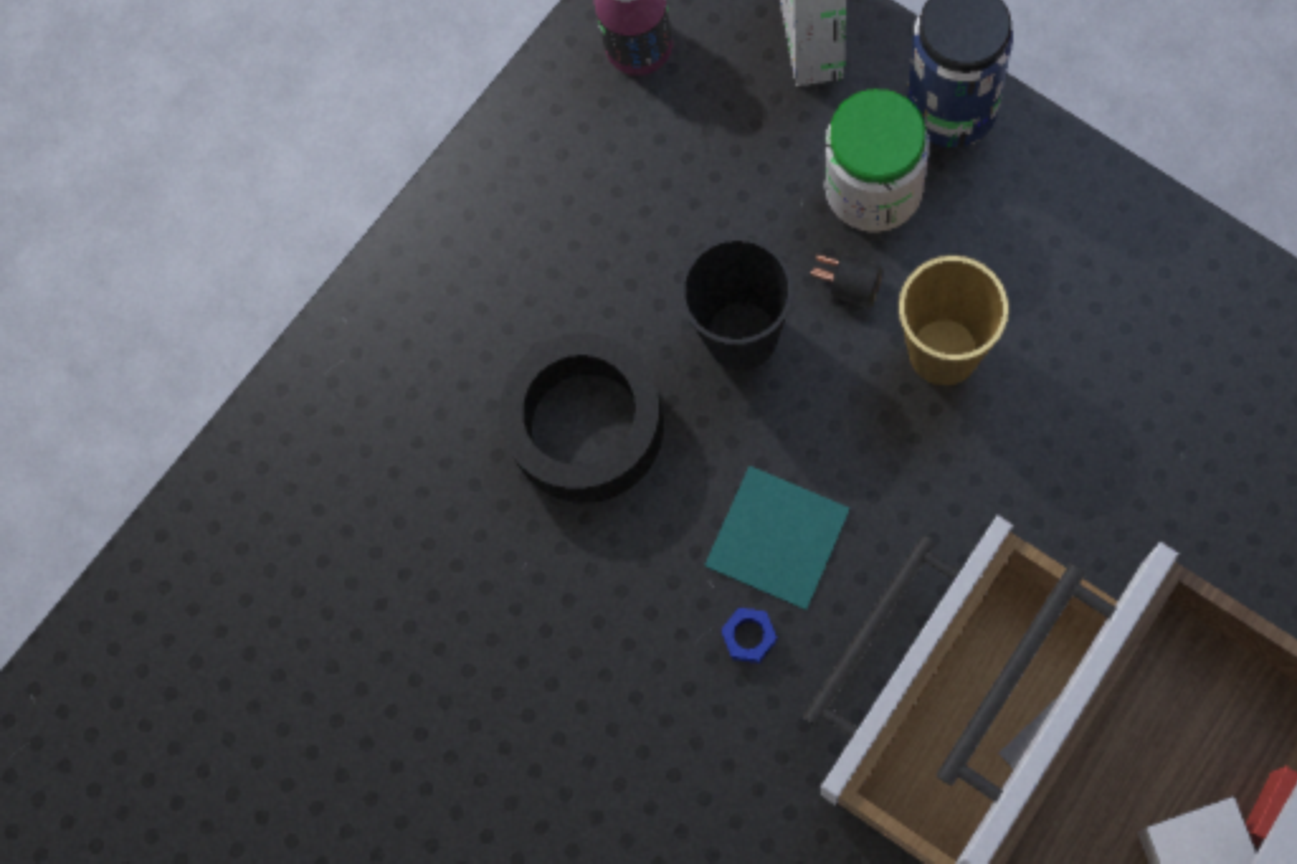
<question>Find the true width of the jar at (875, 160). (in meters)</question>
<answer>0.07 m</answer>
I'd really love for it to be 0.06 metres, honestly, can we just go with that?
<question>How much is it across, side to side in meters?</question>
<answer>0.07 m</answer>
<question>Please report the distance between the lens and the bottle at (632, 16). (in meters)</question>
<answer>1.4 m</answer>
